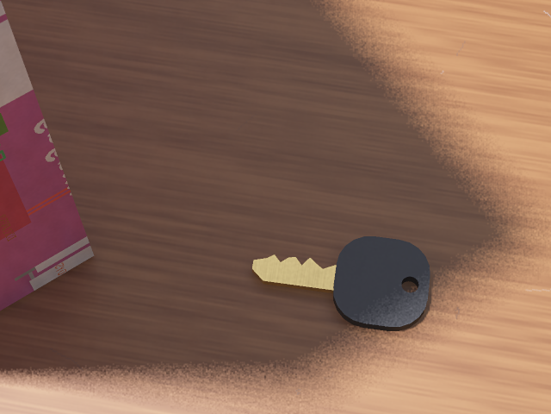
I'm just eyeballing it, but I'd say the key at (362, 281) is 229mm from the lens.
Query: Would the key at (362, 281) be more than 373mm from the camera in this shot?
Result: No.
